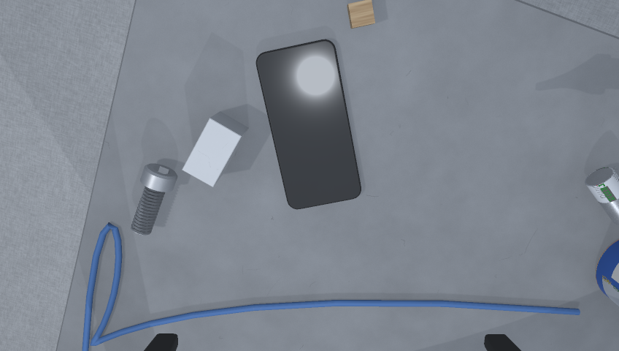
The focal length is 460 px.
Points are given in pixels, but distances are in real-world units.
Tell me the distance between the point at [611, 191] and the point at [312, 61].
About 11.5 inches
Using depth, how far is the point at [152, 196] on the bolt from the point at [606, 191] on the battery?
About 16.3 inches
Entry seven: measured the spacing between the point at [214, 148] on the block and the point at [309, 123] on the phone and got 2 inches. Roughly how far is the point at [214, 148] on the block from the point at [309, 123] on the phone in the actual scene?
2 inches
